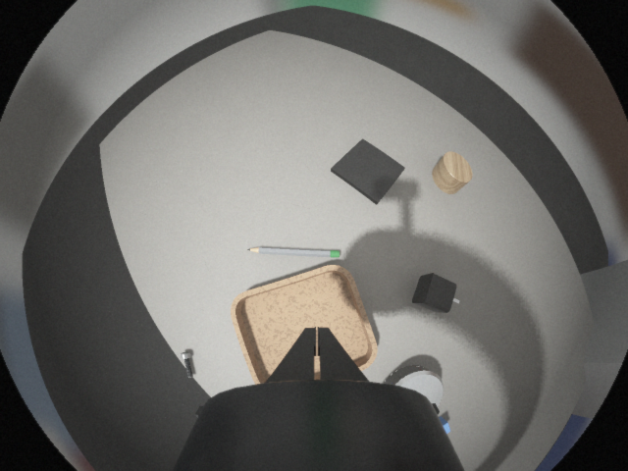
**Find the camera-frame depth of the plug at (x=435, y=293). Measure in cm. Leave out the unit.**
20.8

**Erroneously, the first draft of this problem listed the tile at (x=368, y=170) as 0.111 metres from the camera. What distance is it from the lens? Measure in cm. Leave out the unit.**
29

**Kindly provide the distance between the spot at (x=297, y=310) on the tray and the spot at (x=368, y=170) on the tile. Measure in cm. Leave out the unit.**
21.8

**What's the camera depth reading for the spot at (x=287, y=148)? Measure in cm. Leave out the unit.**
31.2

